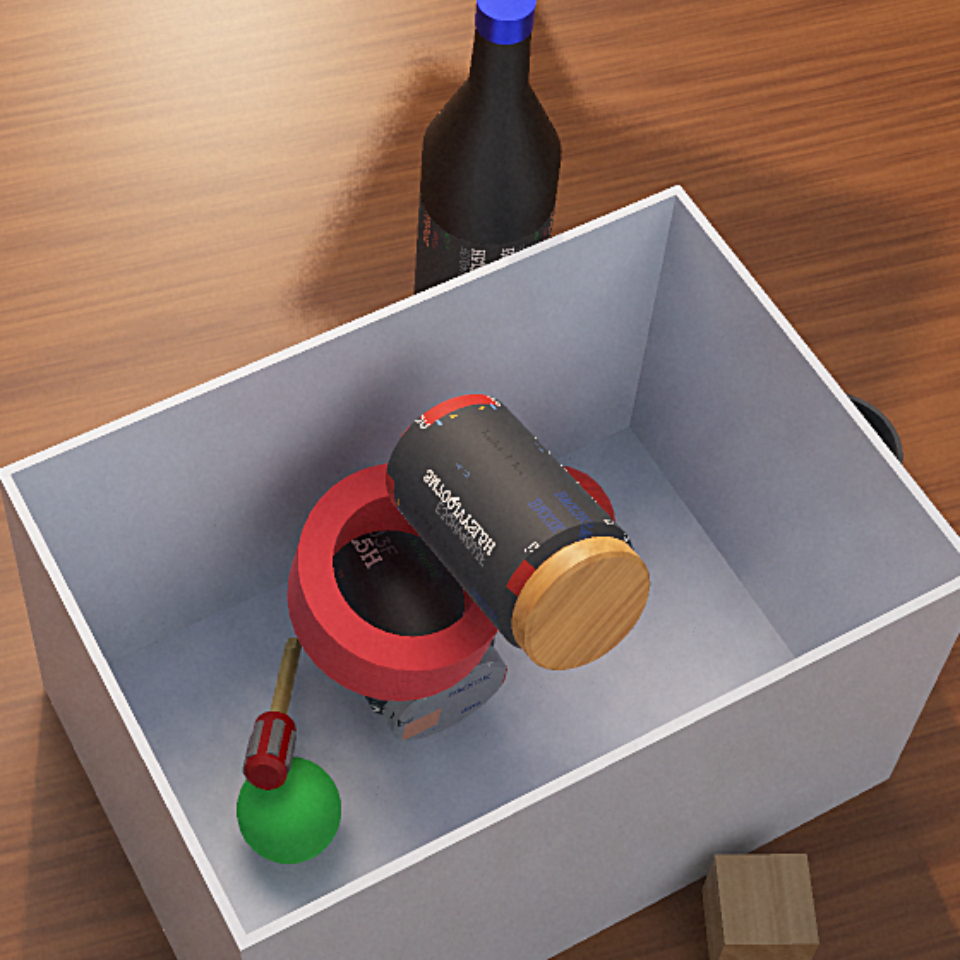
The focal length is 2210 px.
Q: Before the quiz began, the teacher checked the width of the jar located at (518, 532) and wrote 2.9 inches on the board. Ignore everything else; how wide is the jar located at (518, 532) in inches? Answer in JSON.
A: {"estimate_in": 2.9}
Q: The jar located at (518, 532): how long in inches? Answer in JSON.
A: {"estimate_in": 5.8}
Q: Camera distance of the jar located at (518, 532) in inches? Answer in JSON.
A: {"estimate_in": 40.7}
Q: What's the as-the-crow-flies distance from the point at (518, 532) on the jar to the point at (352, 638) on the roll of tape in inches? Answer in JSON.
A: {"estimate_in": 5}
